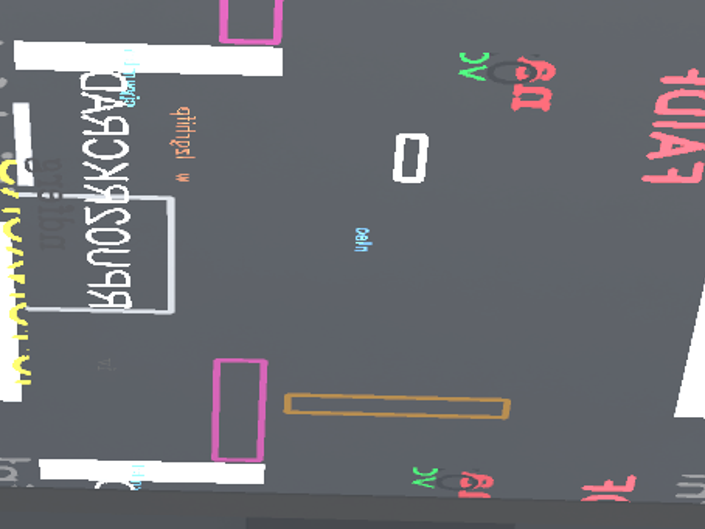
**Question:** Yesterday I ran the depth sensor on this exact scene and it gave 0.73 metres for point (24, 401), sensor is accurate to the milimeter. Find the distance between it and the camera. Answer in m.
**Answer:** 0.73 metres.

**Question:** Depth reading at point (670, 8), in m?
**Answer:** 0.621 metres.

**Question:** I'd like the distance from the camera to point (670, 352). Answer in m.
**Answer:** 0.714 metres.

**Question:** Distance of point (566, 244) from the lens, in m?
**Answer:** 0.682 metres.

